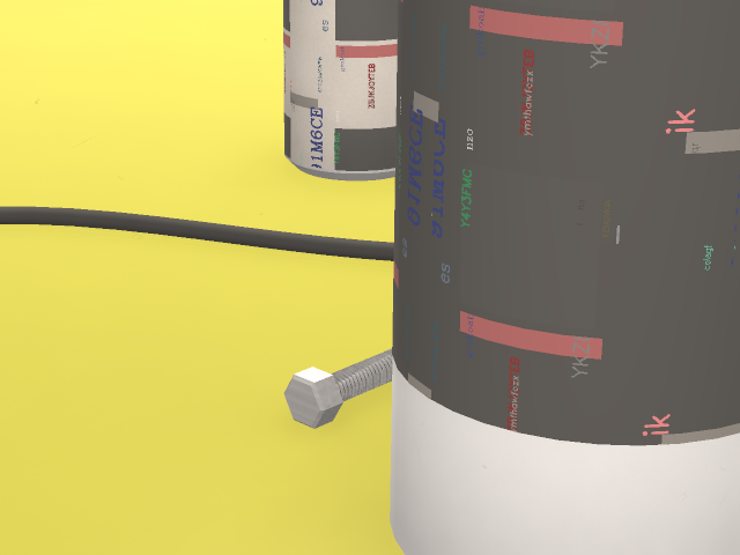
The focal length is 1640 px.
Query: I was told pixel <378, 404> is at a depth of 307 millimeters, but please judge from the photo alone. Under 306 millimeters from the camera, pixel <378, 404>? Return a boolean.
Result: False
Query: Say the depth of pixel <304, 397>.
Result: It's 402 millimeters away.
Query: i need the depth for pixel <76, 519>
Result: 360 millimeters from the camera.
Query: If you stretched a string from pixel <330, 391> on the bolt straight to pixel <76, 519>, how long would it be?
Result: approx 73 millimeters
